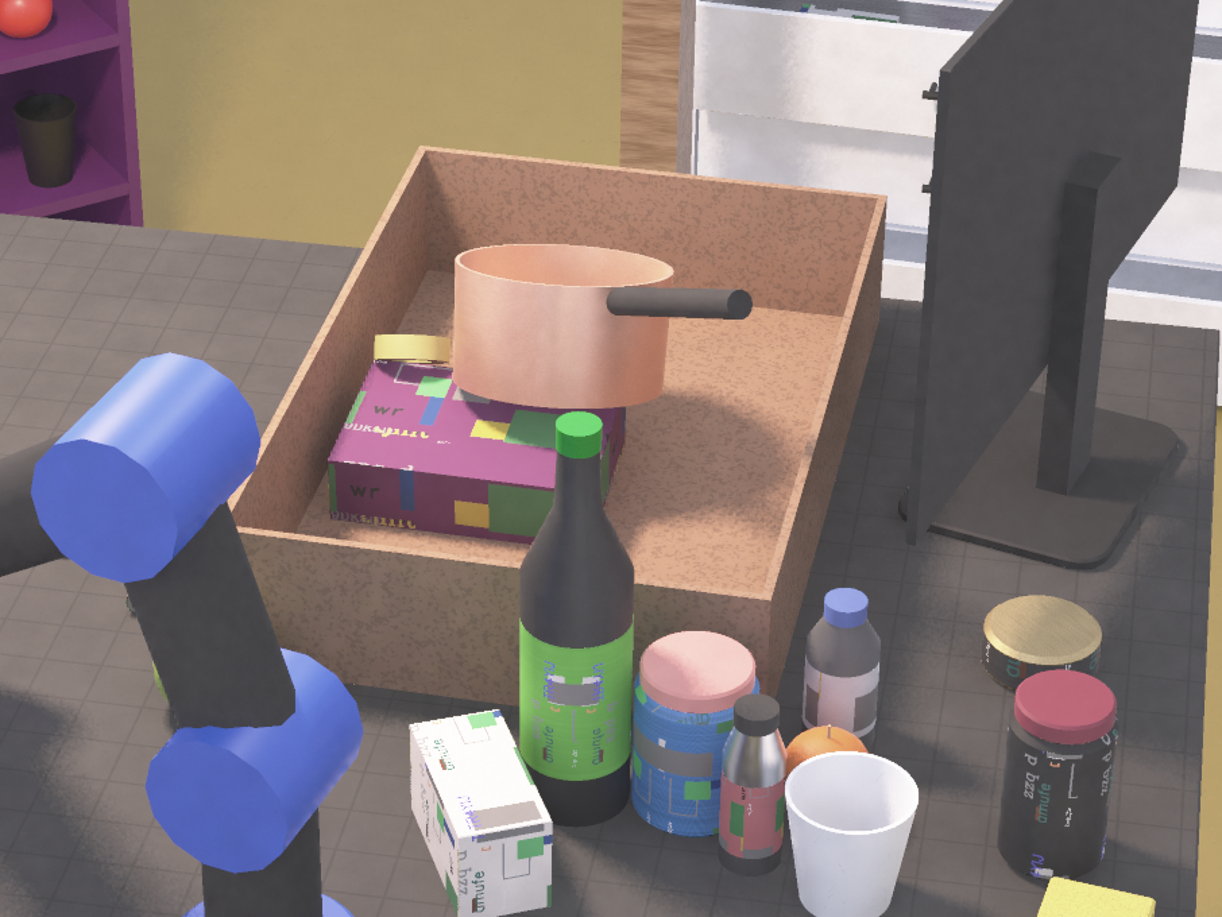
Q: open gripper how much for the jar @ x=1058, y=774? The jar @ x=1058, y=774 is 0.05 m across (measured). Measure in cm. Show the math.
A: Physical size ≈ 5.0 cm (your figure)
No estimate is needed, so the answer is 5.0 cm.
